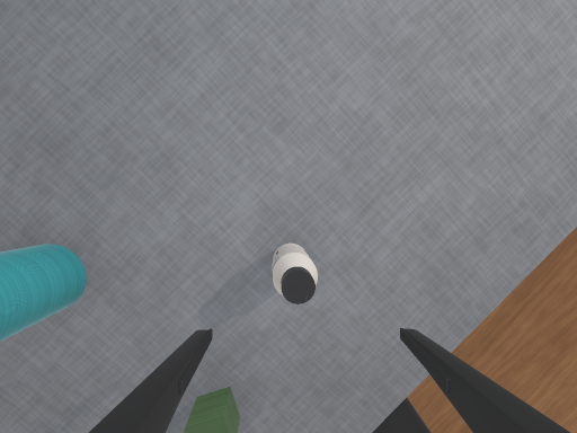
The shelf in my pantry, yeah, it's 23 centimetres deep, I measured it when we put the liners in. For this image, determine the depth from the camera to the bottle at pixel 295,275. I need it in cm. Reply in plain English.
The camera is 20.4 centimetres from the bottle at pixel 295,275.
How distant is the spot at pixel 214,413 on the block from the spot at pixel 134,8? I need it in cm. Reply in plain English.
Just about 47.1 centimetres.
